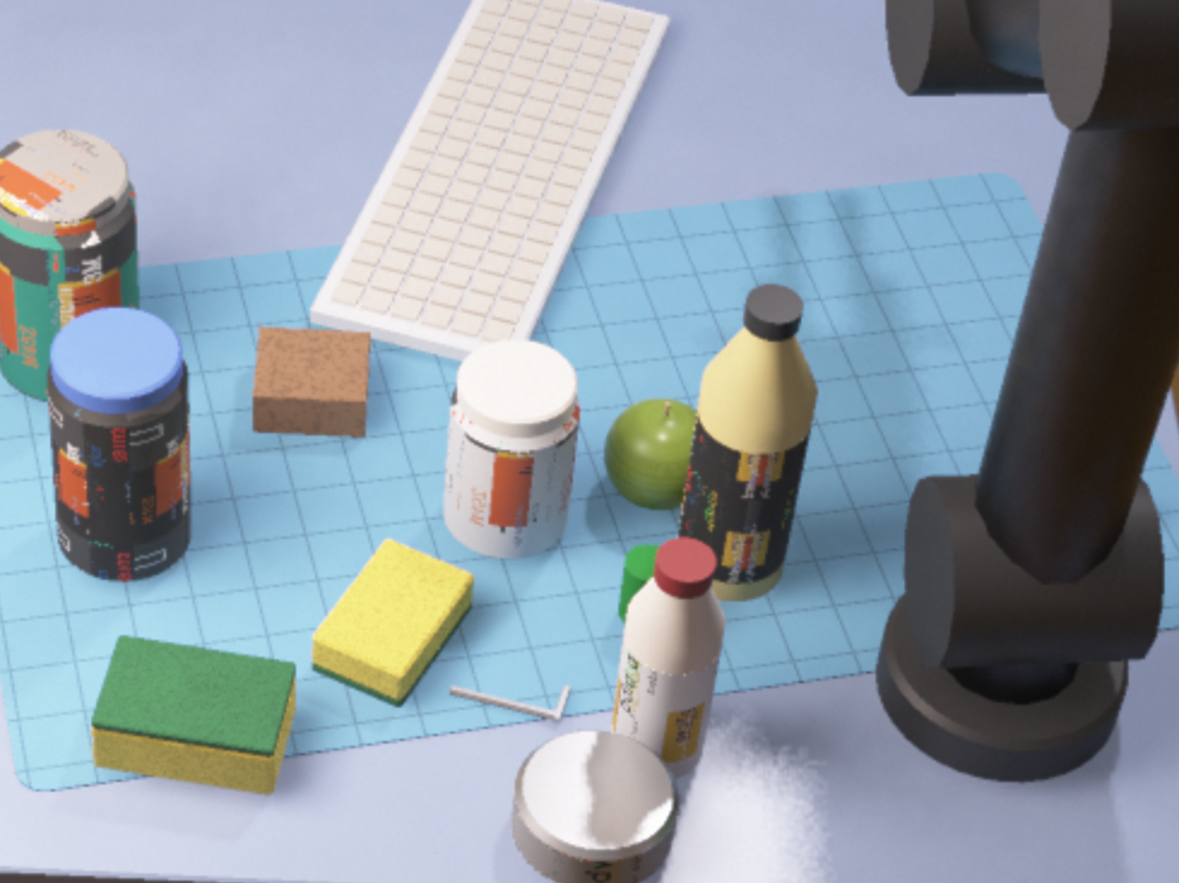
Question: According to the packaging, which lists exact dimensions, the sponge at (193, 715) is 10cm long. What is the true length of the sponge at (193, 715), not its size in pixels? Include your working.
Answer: True size = 10.0 cm (from the question)
So the length is 10.0 cm.
